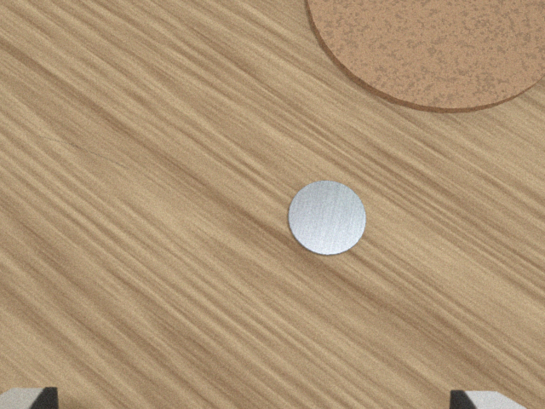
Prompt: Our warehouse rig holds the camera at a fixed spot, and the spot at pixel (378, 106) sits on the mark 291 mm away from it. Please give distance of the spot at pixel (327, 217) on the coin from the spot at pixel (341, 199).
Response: Approximately 10 mm

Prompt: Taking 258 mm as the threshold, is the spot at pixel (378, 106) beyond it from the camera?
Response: Yes

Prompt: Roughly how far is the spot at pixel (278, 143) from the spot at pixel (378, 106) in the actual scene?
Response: Approximately 50 mm

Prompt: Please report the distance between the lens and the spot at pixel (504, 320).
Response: Approximately 263 mm

